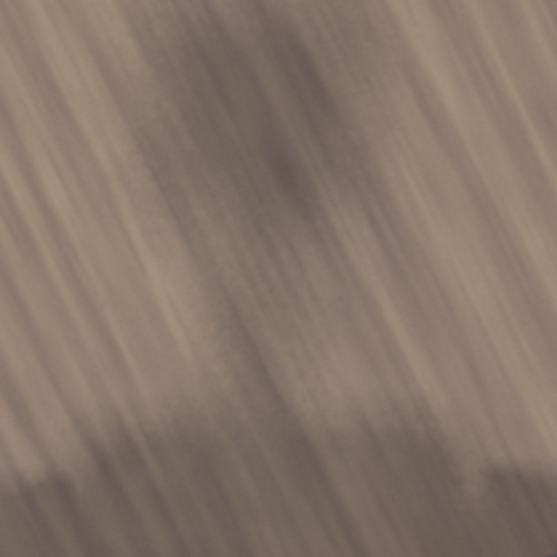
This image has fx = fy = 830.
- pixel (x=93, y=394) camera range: 19.4 cm
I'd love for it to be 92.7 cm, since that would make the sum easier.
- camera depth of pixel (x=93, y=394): 19.4 cm
